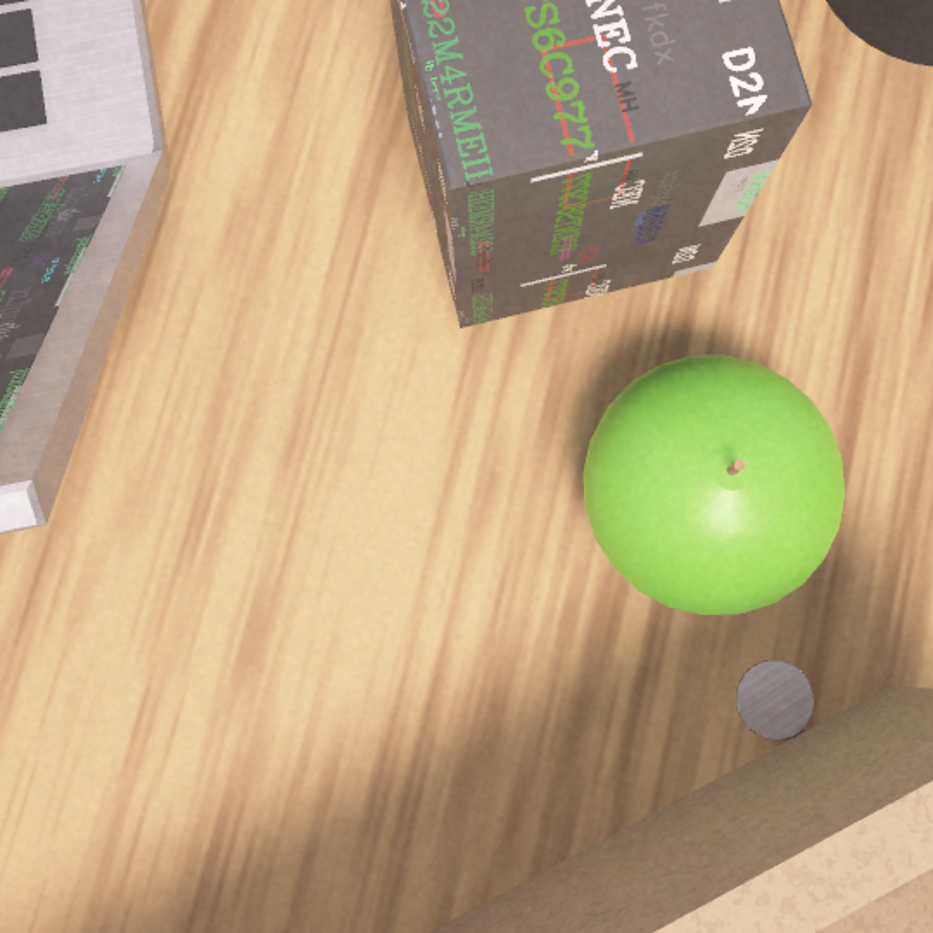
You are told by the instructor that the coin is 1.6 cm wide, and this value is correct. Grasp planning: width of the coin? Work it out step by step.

Real span ≈ 1.6 cm (as stated)
No estimate is needed, so the answer is 1.6 cm.
